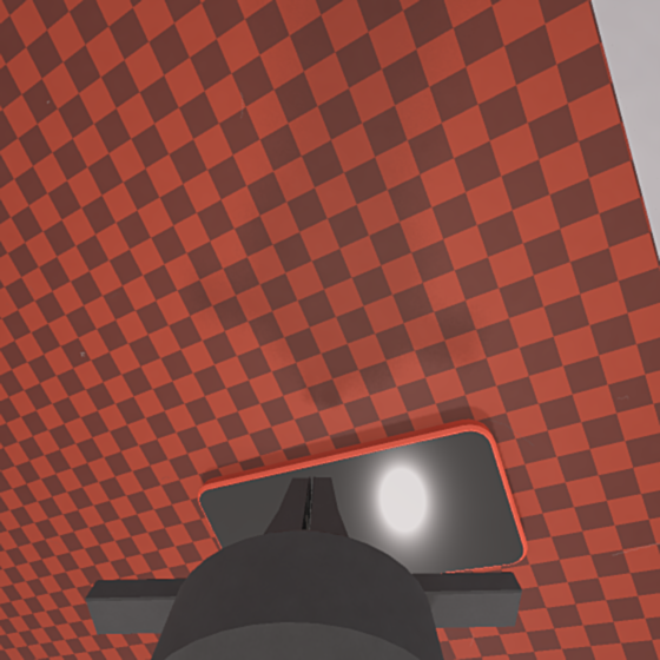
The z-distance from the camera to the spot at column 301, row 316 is 15.9 cm.
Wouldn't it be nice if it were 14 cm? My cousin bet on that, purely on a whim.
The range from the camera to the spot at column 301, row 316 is 15.9 cm.
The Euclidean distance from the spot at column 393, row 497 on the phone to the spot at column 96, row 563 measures 20.6 cm.
